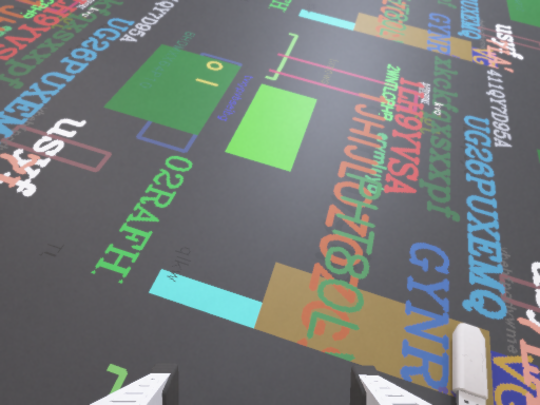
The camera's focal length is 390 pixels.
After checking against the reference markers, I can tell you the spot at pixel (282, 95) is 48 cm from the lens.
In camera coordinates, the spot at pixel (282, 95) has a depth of 48 cm.
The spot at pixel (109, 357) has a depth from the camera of 28 cm.
